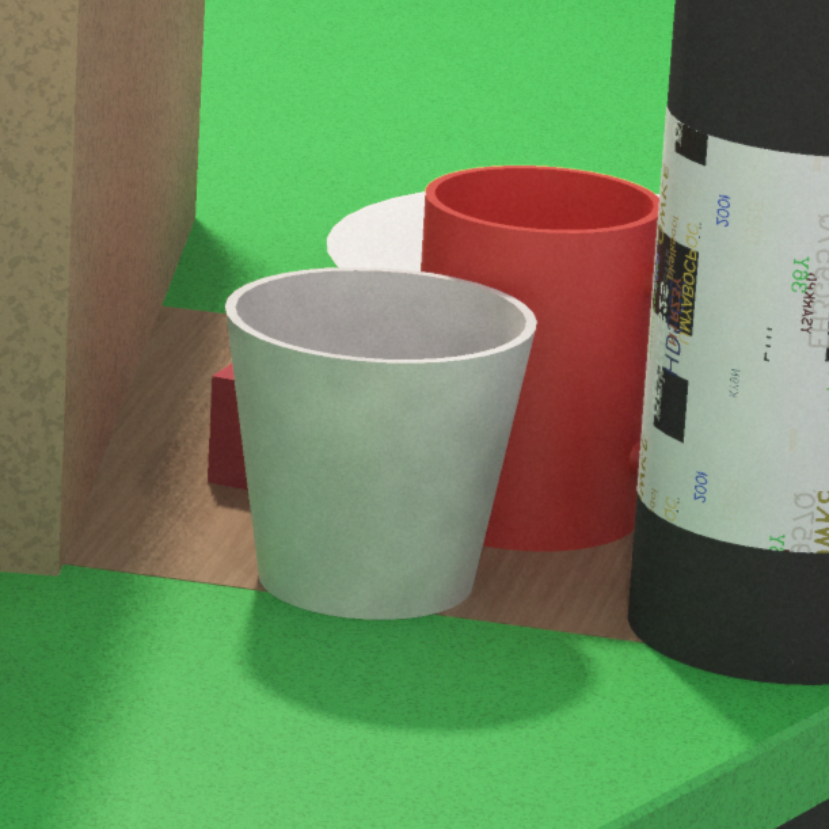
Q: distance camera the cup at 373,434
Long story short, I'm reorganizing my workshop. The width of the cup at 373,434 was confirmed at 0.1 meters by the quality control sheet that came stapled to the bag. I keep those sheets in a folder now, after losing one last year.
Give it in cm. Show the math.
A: Physical size = 10.0 cm (as stated)
Endpoints: (243, 443), (506, 443)
Apparent size = 506 - 243 = 263 px
Focal length ≈ 4540 px
Depth = focal length · physical size / apparent size = 4540 · 10.0 / 263 = 172.6 cm
